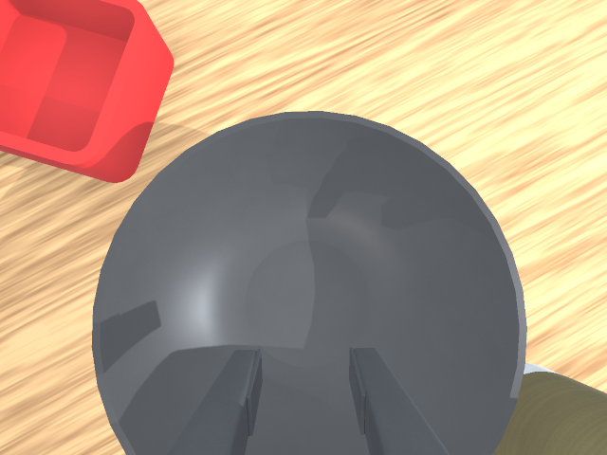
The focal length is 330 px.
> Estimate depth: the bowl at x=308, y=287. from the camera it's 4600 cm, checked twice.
That 4600 cm doesn't fit this picture. I'd estimate 17.7 cm.
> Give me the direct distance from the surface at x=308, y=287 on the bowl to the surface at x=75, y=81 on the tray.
About 17.6 cm apart.
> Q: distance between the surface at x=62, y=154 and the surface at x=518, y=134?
About 24 cm, straight-line.
